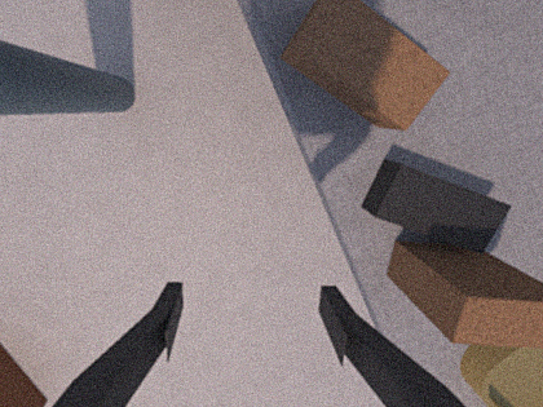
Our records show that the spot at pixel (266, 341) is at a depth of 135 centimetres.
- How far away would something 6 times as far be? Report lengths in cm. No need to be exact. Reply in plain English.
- It works out to 810 centimetres.
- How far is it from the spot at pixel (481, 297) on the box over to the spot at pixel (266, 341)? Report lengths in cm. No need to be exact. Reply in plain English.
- The distance from the spot at pixel (481, 297) on the box to the spot at pixel (266, 341) is 123 centimetres.
